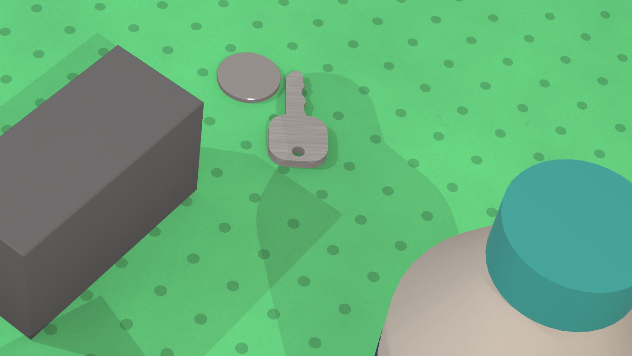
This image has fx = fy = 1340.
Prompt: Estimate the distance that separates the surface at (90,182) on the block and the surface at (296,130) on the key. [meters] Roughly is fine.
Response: approx. 0.09 m

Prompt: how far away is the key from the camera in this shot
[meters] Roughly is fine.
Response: approx. 0.42 m

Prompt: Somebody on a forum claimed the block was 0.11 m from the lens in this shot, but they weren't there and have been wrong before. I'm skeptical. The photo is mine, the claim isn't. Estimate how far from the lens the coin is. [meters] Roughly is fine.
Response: approx. 0.44 m

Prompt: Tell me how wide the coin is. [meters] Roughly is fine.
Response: approx. 0.02 m

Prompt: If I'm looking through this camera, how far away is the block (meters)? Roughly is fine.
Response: approx. 0.35 m

